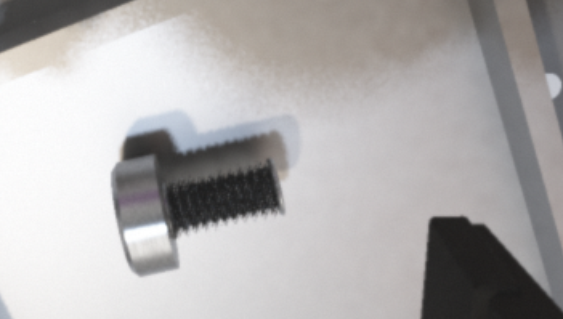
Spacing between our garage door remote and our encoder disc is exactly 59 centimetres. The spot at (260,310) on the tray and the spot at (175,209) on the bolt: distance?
5.5 centimetres

